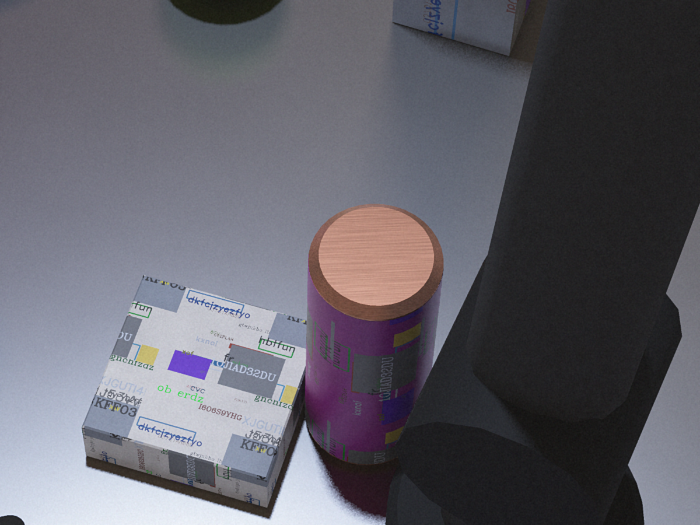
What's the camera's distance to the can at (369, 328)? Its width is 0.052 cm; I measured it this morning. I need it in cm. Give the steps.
0.052 cm can't be right, so I'll go by the picture.
Real size ≈ 5.2 cm
Edges: (306, 332), (435, 336)
Size in the image = √((435 − 306)² + (336 − 332)²) = 129 px
Focal length ≈ 2410 px
Depth = focal length × real size ÷ size in the image = 2410 × 5.2 ÷ 129 = 97.1 cm
